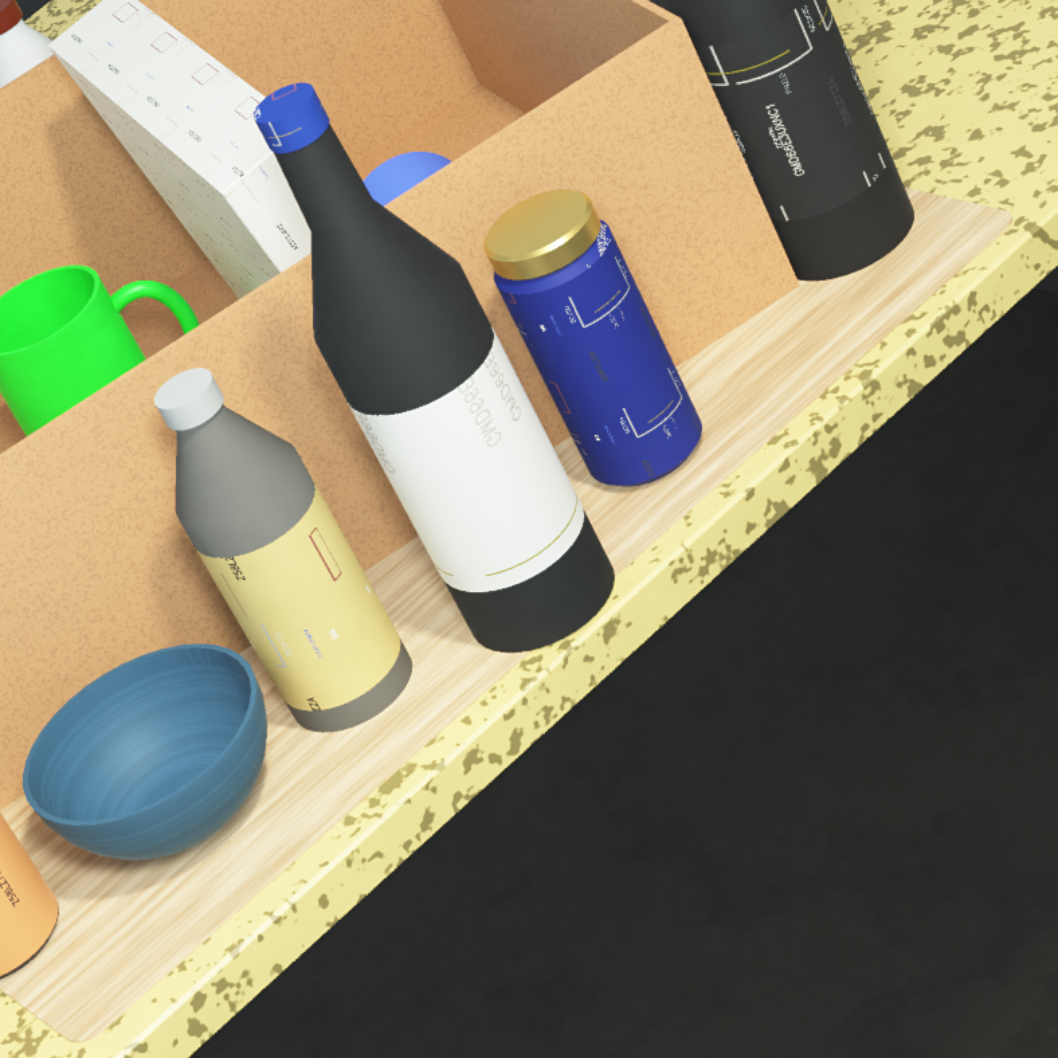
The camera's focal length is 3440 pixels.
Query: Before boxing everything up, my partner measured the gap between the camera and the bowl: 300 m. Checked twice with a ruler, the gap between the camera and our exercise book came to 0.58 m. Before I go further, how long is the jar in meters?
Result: 0.16 m
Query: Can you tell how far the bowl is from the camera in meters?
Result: Roughly 1.72 m. The 300 m figure must have the wrong number or unit.
